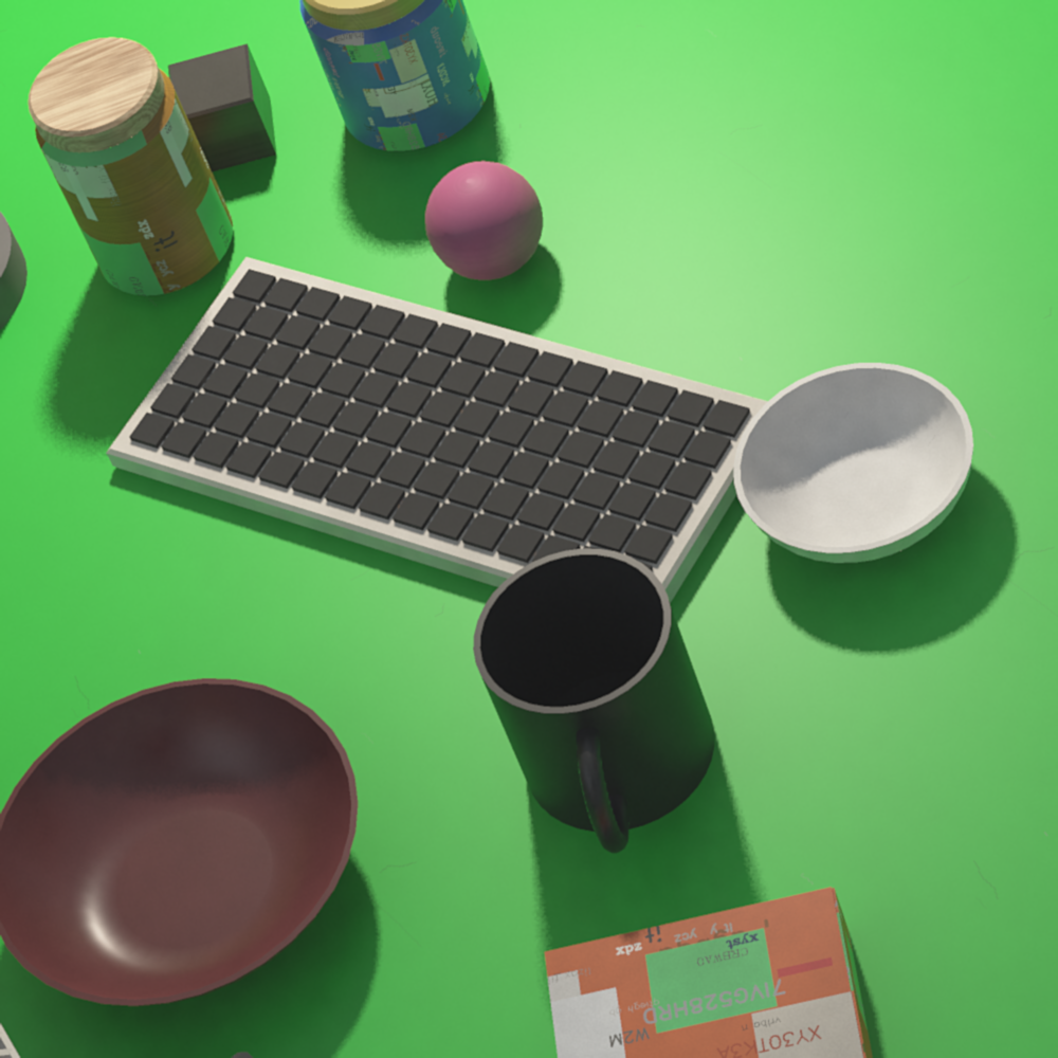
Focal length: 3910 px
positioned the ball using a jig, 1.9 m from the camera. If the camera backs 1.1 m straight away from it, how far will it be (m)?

3 m

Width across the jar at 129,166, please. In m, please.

~0.07 m

